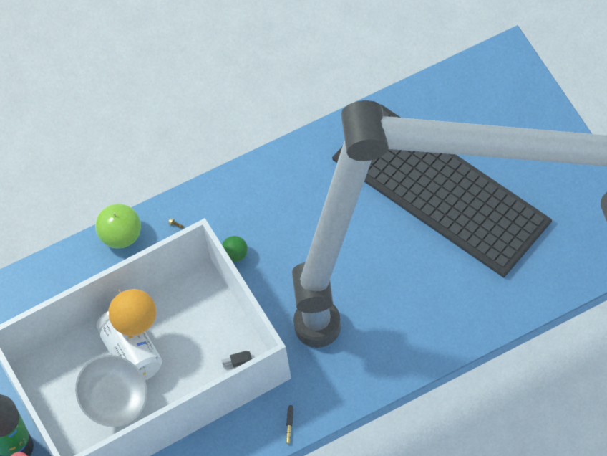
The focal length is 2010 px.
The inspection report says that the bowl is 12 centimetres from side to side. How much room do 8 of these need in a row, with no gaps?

96 centimetres

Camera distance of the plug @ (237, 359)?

350 centimetres

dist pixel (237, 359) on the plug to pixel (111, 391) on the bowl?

23 centimetres

